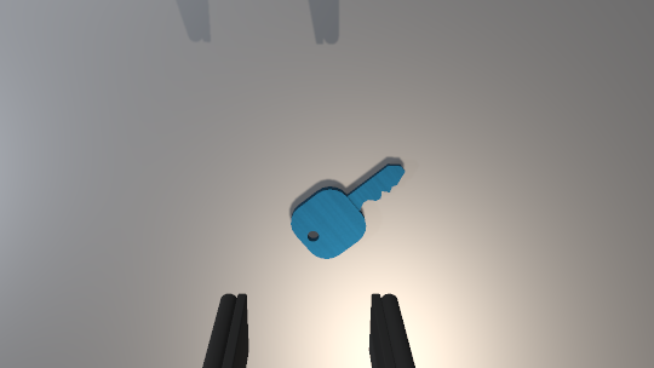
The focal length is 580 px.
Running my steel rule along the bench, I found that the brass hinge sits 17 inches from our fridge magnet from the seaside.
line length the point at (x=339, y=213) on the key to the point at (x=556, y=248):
3 inches
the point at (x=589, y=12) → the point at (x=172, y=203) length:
5.7 inches
